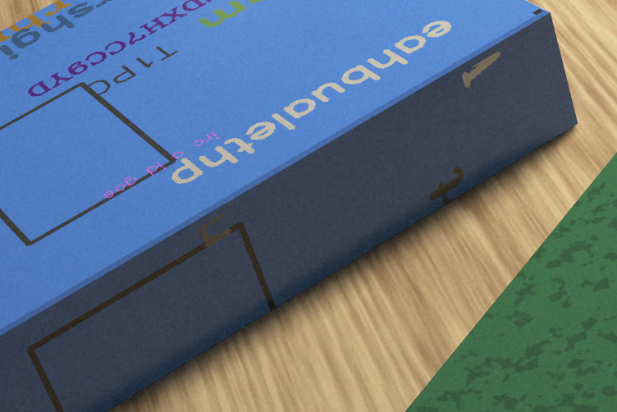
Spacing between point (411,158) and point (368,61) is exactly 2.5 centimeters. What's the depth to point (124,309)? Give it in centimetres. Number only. 38.5
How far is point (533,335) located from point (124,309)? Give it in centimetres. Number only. 10
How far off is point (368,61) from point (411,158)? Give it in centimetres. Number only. 2.5
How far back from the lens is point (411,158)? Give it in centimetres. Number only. 40.8
